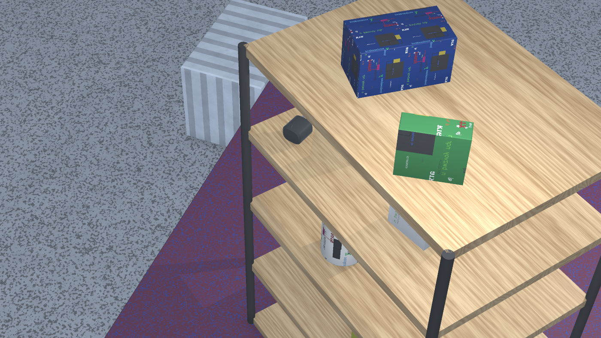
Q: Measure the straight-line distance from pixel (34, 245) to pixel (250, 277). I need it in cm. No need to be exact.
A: Estimated: 130 centimetres.
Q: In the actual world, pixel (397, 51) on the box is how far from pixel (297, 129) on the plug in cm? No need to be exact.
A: It's about 23 centimetres.
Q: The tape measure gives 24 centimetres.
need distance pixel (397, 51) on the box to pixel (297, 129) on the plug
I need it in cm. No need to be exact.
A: It comes to 24 centimetres.
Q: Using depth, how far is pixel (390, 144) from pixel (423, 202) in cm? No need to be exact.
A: I get 10 centimetres.
